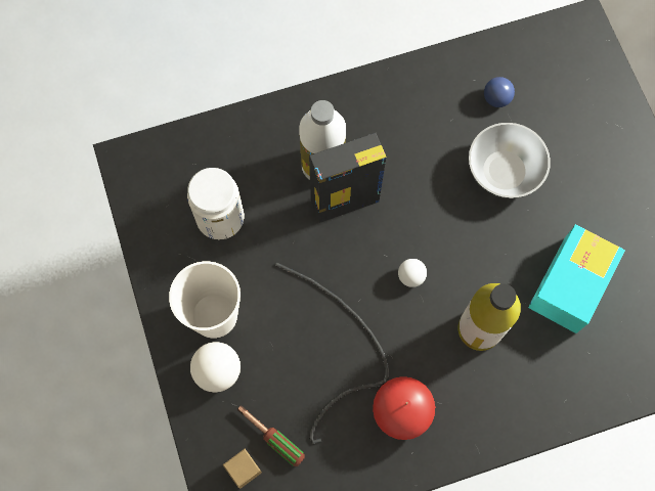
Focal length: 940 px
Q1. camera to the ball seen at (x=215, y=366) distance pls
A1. approximately 1.23 m

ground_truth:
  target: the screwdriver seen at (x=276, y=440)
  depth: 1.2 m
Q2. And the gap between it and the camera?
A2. 1.2 m

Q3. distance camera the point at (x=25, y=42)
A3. approximately 2.11 m

